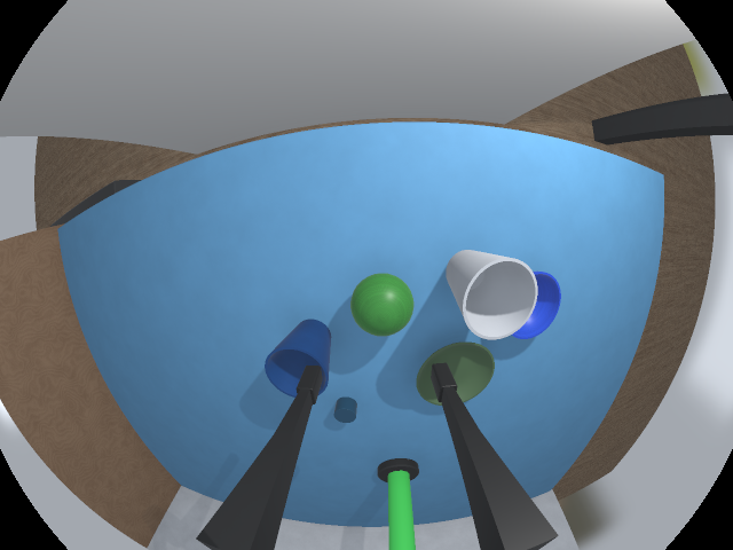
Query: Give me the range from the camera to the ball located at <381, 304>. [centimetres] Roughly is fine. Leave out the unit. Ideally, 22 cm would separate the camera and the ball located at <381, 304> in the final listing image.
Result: 25
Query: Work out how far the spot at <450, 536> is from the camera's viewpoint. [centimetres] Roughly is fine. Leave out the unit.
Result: 49
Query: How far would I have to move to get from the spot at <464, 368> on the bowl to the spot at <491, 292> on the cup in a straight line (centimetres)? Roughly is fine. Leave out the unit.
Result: 14
